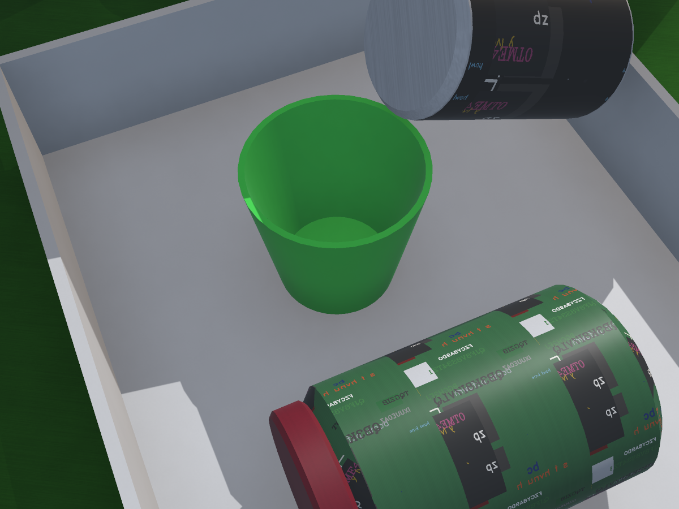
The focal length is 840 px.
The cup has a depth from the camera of 45 cm.
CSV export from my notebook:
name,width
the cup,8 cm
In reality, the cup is 8 cm wide.
